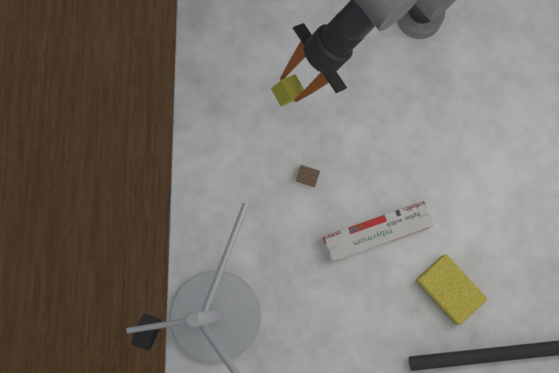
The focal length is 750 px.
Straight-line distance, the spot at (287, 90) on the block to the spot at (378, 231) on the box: 0.308 m.
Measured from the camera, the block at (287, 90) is 1.179 m away.
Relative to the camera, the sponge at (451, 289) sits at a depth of 1.293 m.
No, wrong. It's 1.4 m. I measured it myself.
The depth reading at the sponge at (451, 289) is 1.4 m.
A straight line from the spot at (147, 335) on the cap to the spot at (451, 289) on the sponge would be 0.567 m long.
